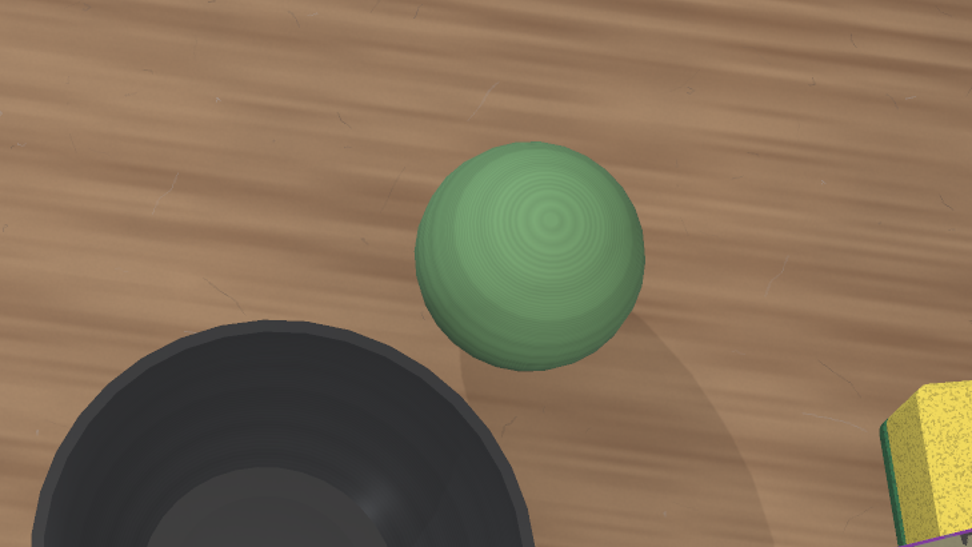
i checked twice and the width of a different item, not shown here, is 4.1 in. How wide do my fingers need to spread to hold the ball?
2.2 in

